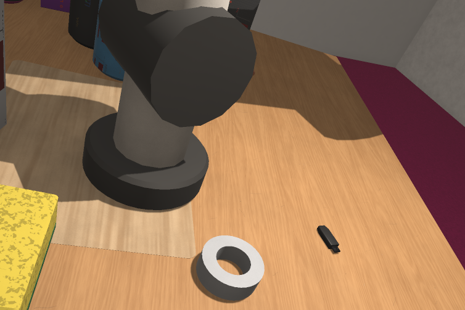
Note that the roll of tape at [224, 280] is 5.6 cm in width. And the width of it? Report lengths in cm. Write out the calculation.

True size = 5.6 cm (as stated)
No estimate is needed, so the answer is 5.6 cm.
